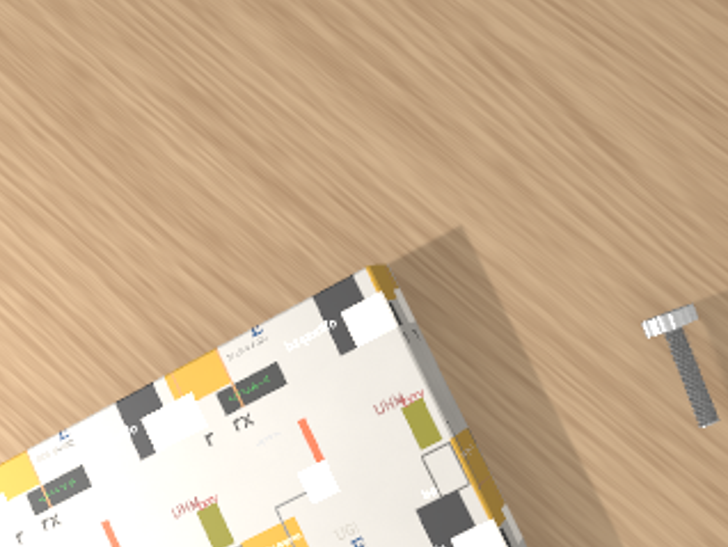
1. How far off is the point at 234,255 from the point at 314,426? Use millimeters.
78 mm
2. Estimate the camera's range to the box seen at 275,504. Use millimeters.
398 mm
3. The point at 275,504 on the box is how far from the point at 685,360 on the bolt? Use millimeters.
157 mm
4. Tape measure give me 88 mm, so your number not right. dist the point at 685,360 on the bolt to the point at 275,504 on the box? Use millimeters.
88 mm
